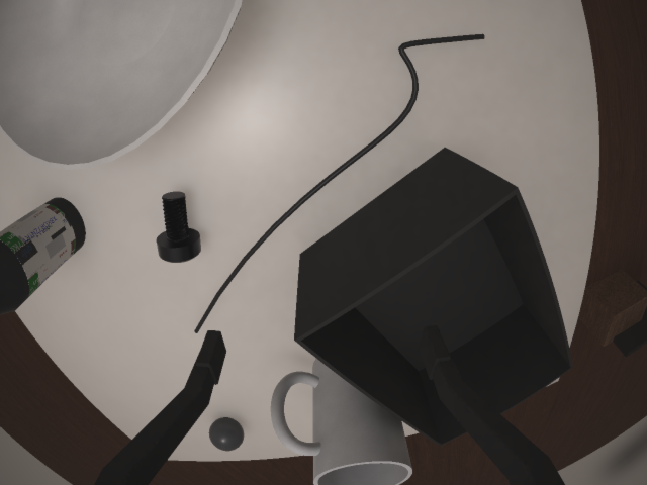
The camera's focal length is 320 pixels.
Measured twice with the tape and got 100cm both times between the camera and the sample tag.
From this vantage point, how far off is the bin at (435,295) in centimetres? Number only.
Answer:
24.2
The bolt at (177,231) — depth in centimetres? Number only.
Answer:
19.2
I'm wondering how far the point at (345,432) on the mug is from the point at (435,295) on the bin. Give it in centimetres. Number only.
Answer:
12.5
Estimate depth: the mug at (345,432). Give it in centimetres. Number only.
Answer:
18.9
